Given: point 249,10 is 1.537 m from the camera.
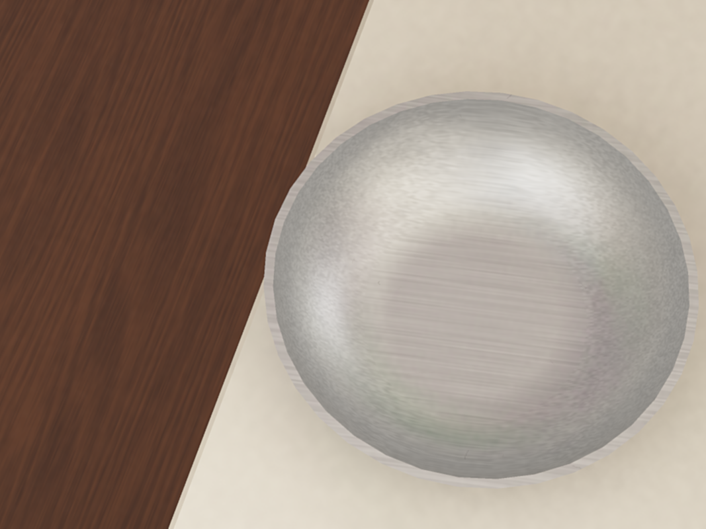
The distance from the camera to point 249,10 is 1.537 m.
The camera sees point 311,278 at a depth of 0.608 m.
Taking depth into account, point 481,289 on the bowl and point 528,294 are 0.017 m apart.
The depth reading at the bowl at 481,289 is 0.62 m.
